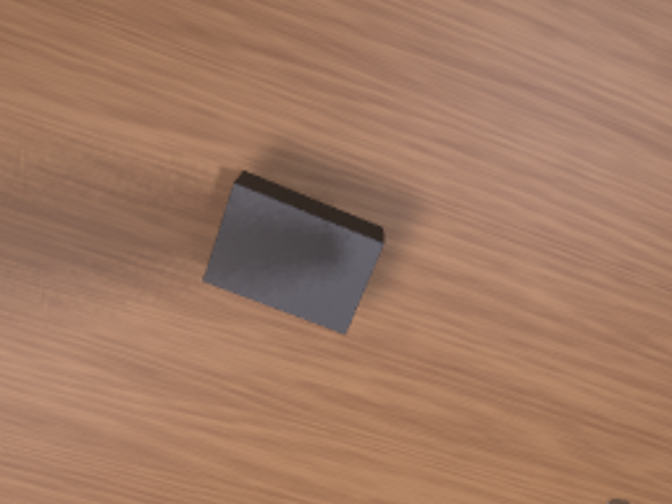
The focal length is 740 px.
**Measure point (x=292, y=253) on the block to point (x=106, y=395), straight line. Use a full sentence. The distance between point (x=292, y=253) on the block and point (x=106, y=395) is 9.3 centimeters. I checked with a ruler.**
Going straight from point (x=292, y=253) on the block to point (x=106, y=395) covers 9.3 centimeters.

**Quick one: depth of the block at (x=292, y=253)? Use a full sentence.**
Measured from the camera, the block at (x=292, y=253) is 22.7 centimeters away.

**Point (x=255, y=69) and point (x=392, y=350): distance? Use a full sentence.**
From point (x=255, y=69) to point (x=392, y=350) it is 9.9 centimeters.

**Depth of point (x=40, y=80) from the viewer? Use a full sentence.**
The range from the camera to point (x=40, y=80) is 23.7 centimeters.

